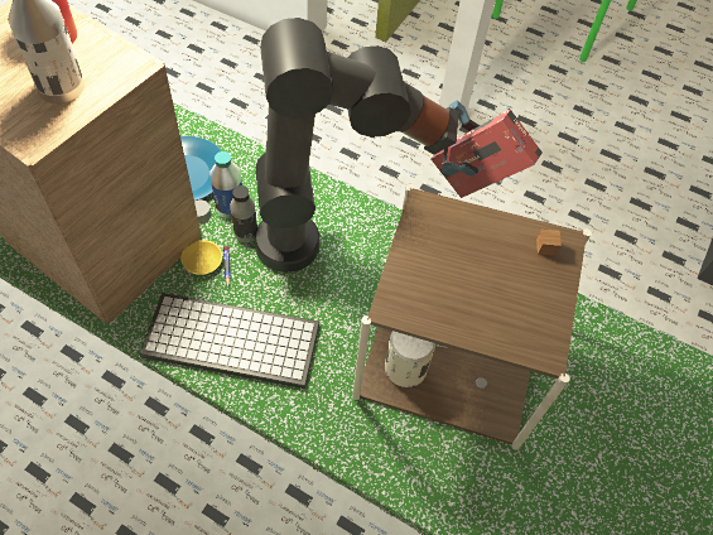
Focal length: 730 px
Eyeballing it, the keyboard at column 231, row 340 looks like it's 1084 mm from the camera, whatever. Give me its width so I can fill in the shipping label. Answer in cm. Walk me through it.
Distance from the camera ~ 130.2 cm
Opposite edges: (223, 373), (235, 307)
Apparent size = sqrt((235 - 223)**2 + (373 - 307)**2) = 67 px
Physical size = distance from the camera * apparent size / focal length = 130.2 * 67 / 730 = 11.9 cm
